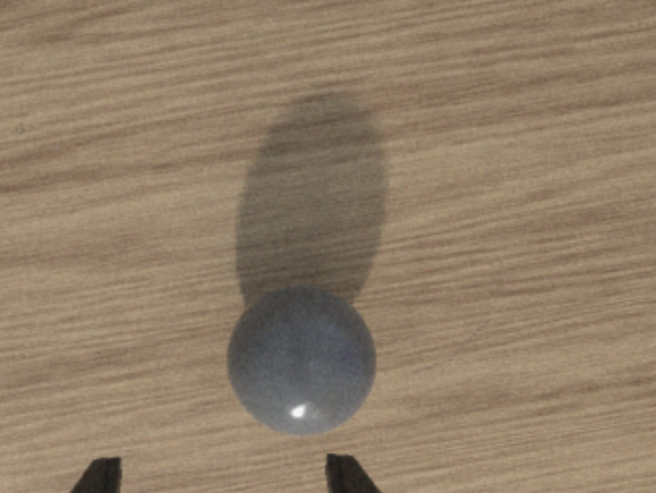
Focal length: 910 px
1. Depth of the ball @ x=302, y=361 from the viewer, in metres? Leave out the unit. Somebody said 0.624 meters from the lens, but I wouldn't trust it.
0.241
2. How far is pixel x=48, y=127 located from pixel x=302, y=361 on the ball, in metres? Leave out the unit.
0.096
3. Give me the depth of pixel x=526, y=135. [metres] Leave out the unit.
0.271
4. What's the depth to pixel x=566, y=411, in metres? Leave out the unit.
0.309
